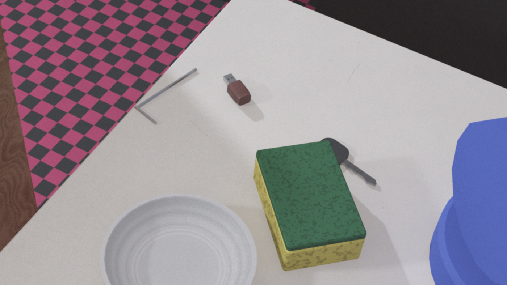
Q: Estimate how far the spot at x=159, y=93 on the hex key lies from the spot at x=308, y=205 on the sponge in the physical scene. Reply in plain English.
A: I get 185 mm.
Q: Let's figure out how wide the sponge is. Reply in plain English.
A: My estimate is 66 mm.
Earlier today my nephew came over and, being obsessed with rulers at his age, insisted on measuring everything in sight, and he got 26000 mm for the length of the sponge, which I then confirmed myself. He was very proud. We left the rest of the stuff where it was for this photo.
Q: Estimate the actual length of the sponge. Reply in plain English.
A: That 26000 mm doesn't fit this picture. I'd estimate 97 mm.
